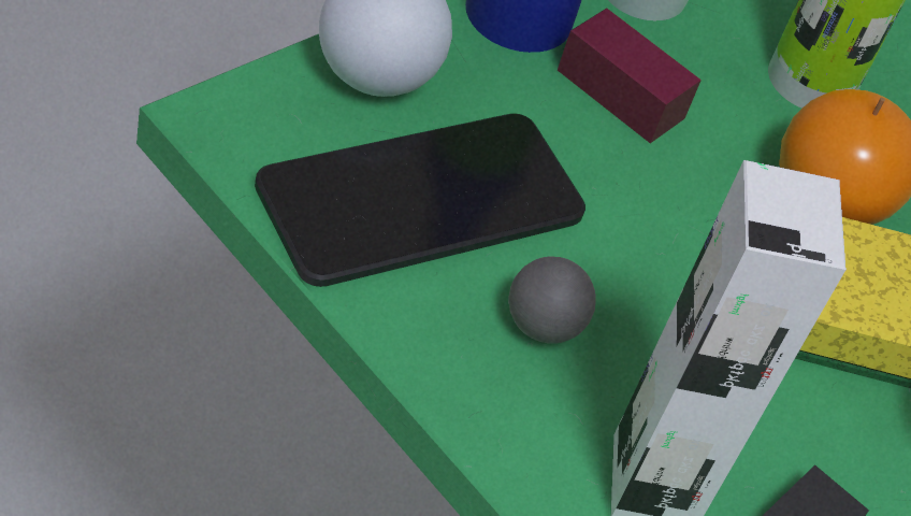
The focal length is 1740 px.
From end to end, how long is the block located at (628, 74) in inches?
3 inches.

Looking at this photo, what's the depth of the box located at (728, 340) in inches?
25.7 inches.

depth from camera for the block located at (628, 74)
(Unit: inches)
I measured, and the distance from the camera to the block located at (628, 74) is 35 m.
It looks closer to 35.1 inches, so I'd double-check that 35 m.

